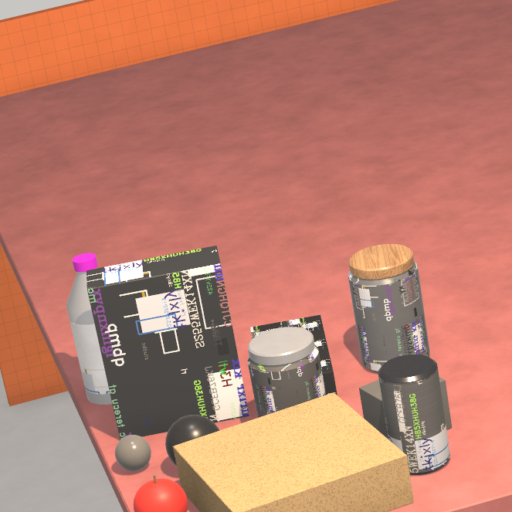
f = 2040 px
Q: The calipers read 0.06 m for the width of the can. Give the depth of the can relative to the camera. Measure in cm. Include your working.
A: True size = 6.0 cm (given)
Edges: (385, 419), (443, 410)
Size in the image = √((443 − 385)² + (419 − 410)²) = 59 px
Depth = focal length × true size ÷ size in the image = 2040 × 6.0 ÷ 59 = 207.5 cm
